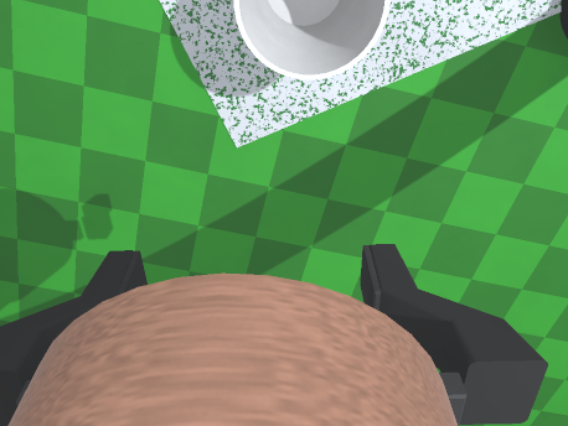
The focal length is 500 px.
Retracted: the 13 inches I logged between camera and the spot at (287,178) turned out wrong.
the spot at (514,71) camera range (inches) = 15
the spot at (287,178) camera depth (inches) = 17
